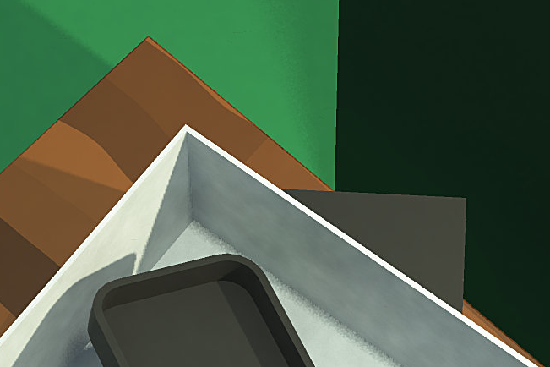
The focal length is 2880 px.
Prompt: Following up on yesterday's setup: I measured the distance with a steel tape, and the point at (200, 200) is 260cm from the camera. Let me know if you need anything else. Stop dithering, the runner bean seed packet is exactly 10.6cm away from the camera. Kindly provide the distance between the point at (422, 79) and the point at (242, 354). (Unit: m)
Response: 0.71 m.

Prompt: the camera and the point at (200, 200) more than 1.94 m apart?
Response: Yes.

